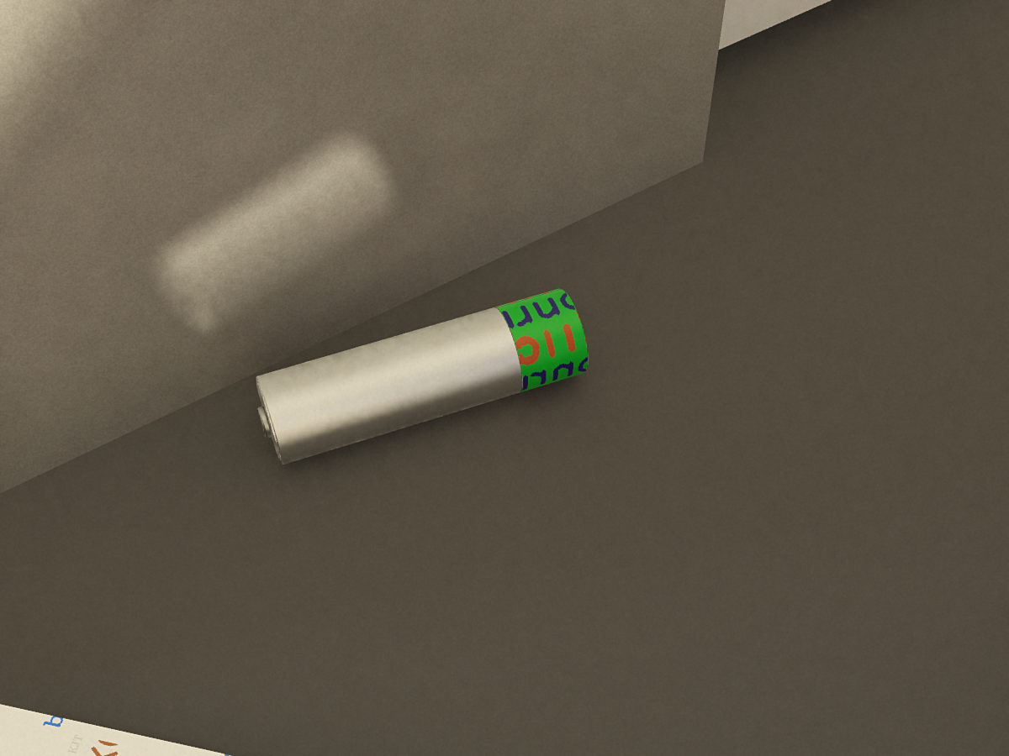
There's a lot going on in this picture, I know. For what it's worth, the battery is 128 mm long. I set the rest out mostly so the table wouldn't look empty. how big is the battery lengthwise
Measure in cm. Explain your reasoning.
Physical span = 12.8 cm, as given
There's nothing to calculate: the length is 12.8 cm.
